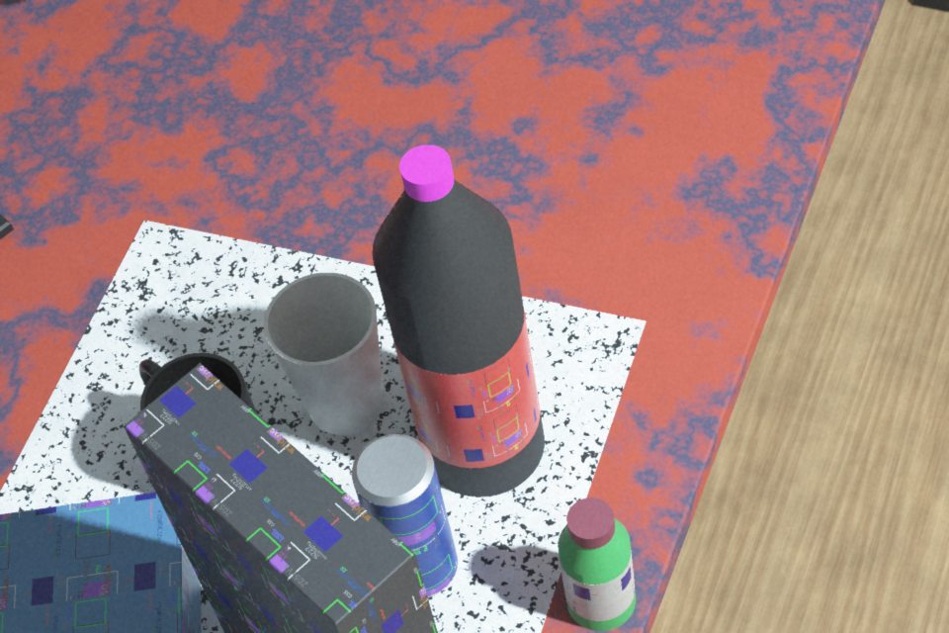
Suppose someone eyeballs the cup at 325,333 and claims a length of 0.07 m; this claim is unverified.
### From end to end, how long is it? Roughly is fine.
0.12 m or so.

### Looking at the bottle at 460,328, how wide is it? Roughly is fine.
Probably around 0.09 m.

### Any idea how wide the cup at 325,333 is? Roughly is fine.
0.07 m

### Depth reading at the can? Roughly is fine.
Depth: 1.21 m.

